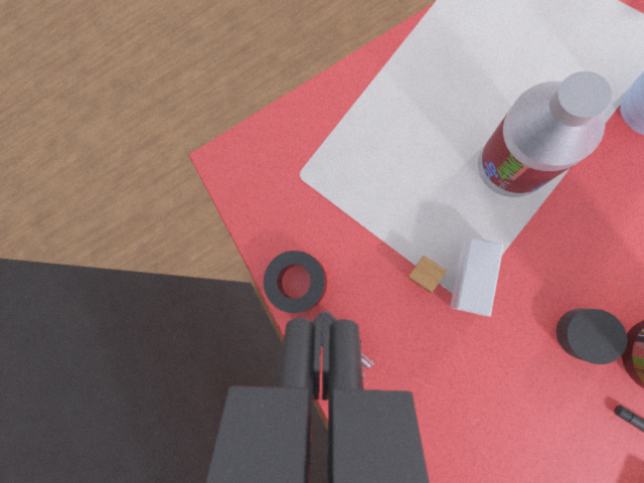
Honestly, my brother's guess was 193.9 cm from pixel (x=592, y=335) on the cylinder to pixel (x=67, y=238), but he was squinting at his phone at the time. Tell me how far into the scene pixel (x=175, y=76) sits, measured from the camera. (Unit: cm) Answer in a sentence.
Pixel (x=175, y=76) has a depth from the camera of 139.2 cm.
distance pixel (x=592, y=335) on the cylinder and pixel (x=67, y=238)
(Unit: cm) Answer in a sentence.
Between pixel (x=592, y=335) on the cylinder and pixel (x=67, y=238), the distance is 154.2 cm.
